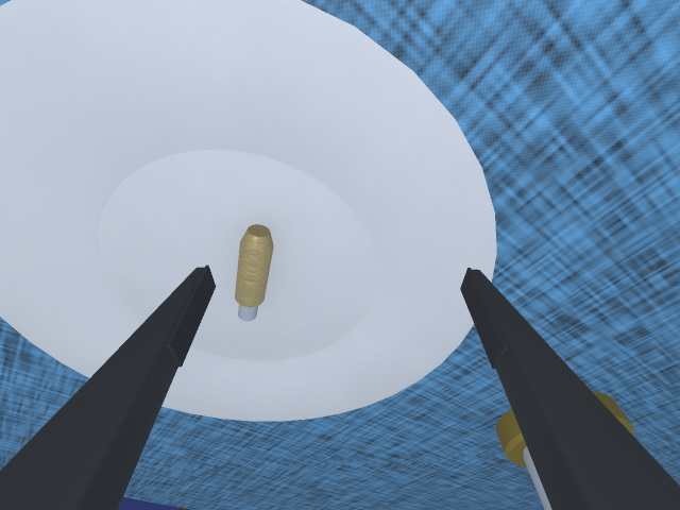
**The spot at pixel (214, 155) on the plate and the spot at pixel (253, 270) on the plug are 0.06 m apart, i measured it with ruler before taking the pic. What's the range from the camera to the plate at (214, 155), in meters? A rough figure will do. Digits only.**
0.15

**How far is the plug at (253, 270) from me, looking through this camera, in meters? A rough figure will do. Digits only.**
0.17

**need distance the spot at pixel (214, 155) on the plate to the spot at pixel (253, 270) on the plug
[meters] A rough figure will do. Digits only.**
0.06

